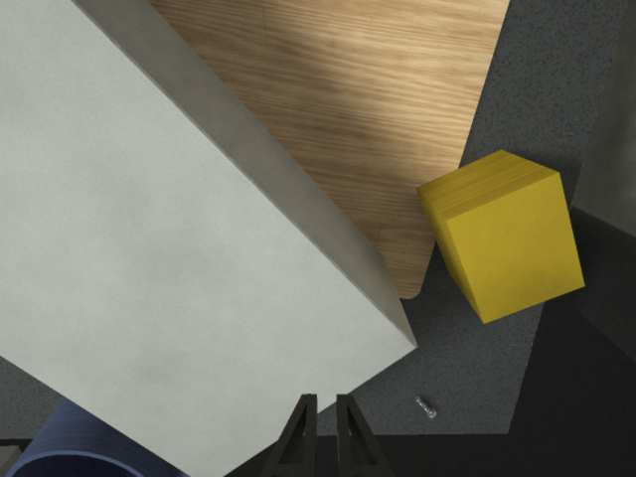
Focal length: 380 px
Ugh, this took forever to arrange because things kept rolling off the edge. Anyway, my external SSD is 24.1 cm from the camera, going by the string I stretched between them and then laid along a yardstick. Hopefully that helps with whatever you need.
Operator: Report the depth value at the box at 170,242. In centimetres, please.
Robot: 14.2 cm
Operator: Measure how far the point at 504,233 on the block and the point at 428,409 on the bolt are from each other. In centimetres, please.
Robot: 18.3 cm
